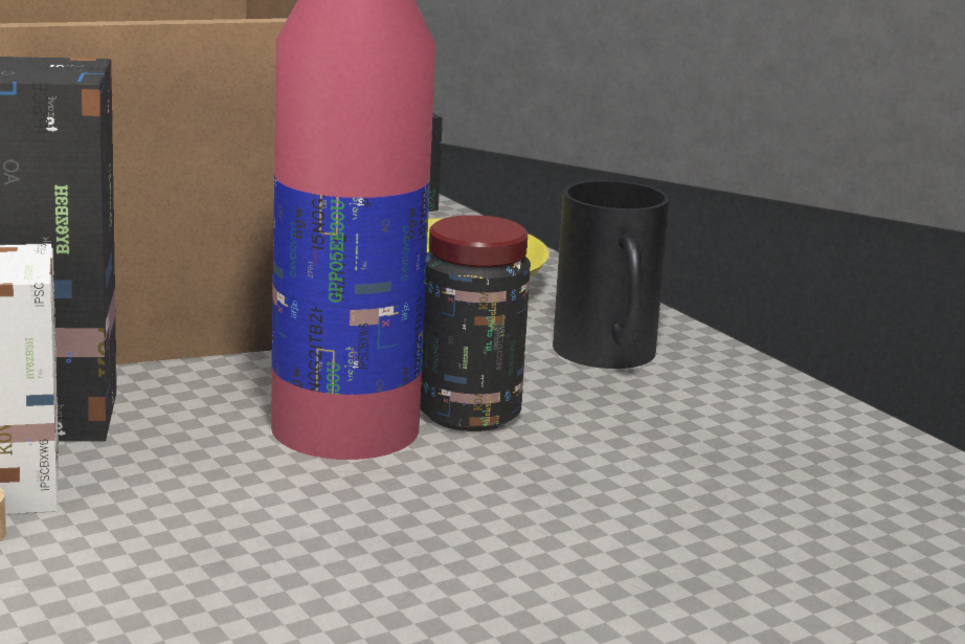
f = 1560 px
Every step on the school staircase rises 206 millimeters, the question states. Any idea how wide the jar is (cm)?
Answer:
6 cm
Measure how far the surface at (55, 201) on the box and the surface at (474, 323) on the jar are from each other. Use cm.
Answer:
24.6 cm
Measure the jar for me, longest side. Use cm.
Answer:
12.7 cm
